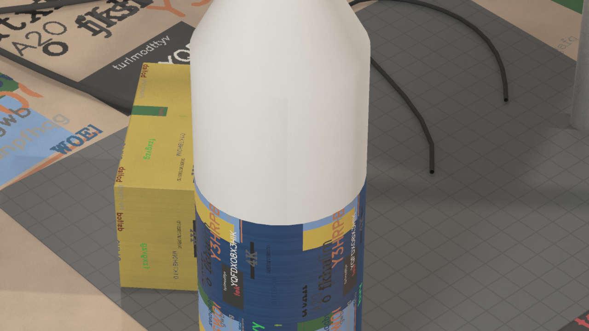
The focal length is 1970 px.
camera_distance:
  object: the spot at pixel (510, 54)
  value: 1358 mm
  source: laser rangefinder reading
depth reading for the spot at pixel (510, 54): 1358 mm
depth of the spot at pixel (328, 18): 927 mm
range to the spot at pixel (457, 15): 1390 mm
